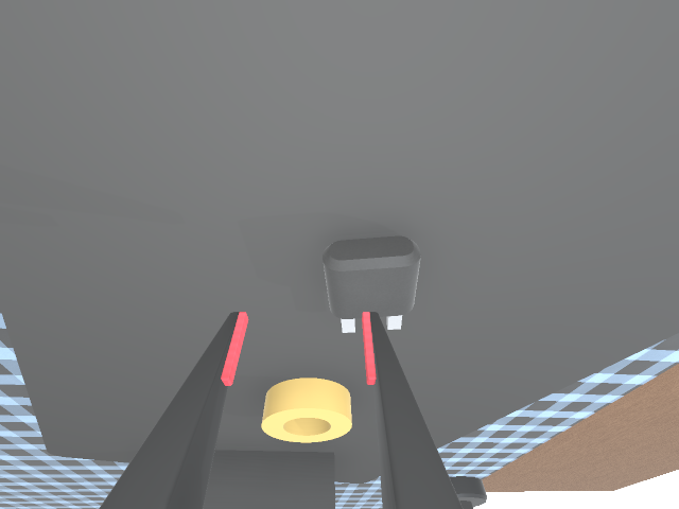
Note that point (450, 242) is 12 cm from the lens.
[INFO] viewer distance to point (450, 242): 12 cm
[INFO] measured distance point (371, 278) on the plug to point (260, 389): 13.7 cm
